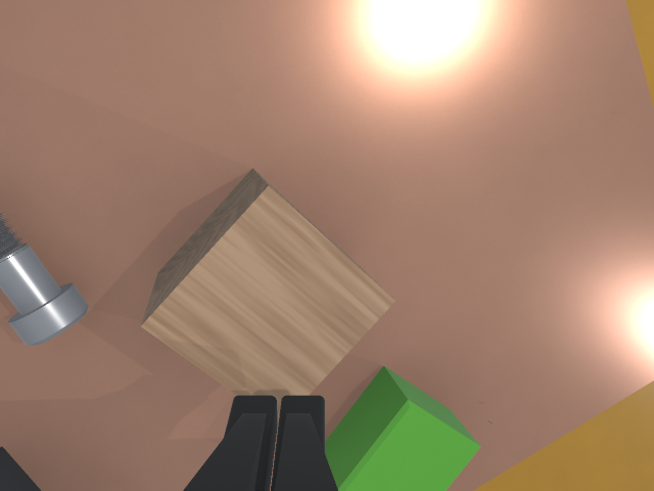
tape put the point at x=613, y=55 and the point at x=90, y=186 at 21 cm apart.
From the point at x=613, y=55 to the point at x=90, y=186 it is 21 cm.
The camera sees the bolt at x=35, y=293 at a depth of 17 cm.
